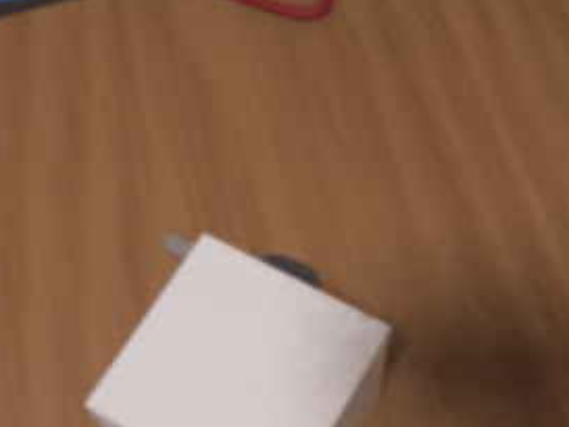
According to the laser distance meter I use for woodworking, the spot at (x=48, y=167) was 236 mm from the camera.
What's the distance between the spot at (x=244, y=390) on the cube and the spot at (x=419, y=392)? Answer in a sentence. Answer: It comes to 58 mm.
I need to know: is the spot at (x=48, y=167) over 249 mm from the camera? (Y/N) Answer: N
